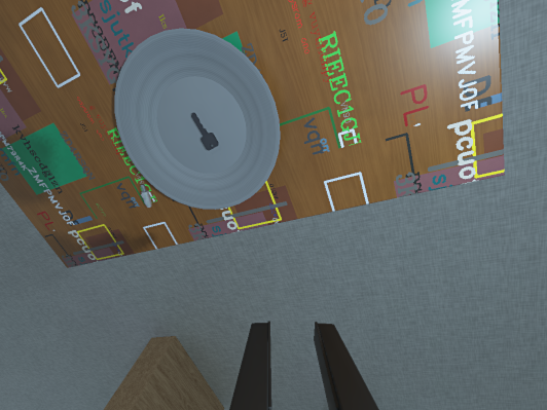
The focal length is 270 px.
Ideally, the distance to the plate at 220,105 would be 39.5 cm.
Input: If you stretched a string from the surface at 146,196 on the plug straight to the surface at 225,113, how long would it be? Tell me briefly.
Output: My estimate is 17.4 cm.
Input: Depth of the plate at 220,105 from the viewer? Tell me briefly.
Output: 31.1 cm.
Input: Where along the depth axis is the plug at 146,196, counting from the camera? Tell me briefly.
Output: It's about 38.7 cm away.
